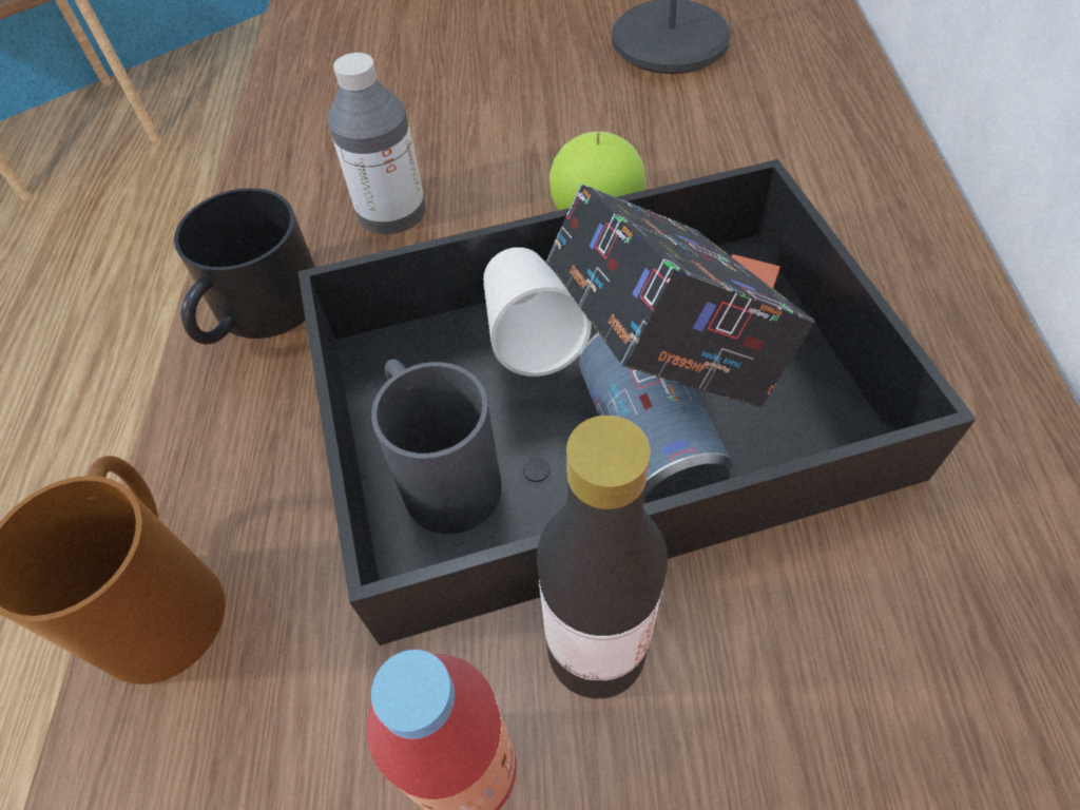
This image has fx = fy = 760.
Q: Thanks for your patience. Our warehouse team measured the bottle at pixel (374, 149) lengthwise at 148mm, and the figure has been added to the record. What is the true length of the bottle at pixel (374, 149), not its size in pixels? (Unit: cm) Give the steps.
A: True size = 14.8 cm, as given
There's nothing to calculate: the length is 14.8 cm.
